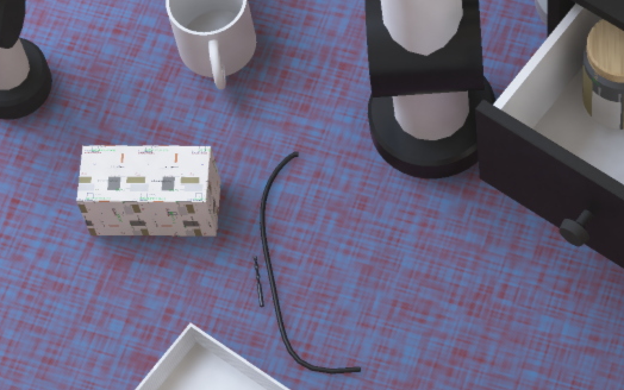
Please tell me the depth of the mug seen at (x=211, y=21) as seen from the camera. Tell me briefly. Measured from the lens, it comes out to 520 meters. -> About 2.35 meters, going by the photo. Is 520 meters a typo?
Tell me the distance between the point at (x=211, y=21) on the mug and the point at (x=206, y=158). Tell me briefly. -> approx 0.21 meters
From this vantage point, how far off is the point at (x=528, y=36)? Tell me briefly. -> I'd estimate 2.31 meters.
